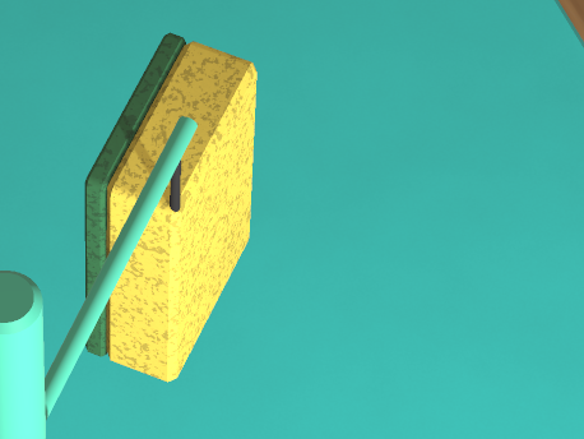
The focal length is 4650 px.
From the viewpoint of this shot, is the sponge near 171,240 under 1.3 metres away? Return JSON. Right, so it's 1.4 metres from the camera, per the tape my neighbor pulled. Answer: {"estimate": false}
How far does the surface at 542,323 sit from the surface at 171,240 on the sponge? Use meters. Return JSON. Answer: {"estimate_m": 0.22}
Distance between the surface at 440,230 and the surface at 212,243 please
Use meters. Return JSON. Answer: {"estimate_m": 0.17}
